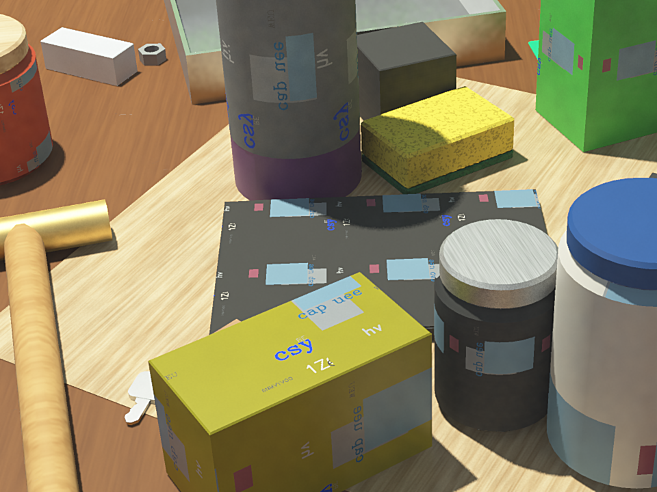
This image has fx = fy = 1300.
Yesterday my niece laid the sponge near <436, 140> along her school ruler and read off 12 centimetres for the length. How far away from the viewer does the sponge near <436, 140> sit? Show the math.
Actual size = 12.0 cm, as given
Opposite edges: (367, 164), (511, 115)
Size in the image = sqrt((511 - 367)**2 + (164 - 115)**2) = 152 px
Distance from the camera = focal length * actual size / size in the image = 1300 * 12.0 / 152 = 102.6 cm
